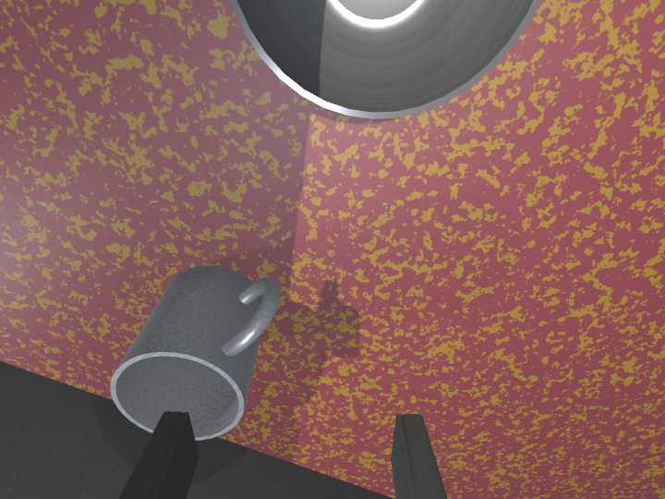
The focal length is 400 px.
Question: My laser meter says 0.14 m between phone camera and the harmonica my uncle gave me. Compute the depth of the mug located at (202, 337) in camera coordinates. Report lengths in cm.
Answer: 22.6 cm

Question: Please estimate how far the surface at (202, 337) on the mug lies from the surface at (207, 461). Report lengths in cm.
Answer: 60.2 cm

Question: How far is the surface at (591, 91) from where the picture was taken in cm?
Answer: 22.3 cm

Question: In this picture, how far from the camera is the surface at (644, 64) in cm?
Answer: 21.6 cm

